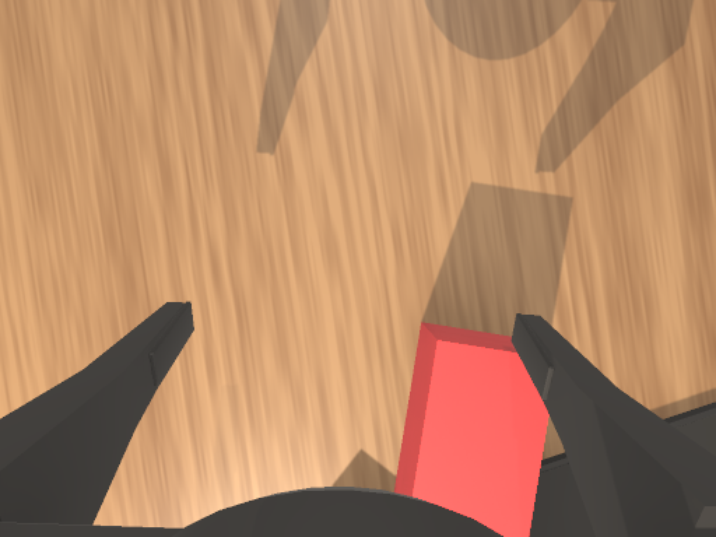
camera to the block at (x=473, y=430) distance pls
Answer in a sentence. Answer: Its depth is about 16.7 centimeters.
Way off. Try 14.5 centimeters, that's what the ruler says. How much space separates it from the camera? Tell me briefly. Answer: 14.5 centimeters, as you mentioned.
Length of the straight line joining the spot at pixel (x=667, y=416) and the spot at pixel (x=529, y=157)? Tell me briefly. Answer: Straight line: 11.6 centimeters.
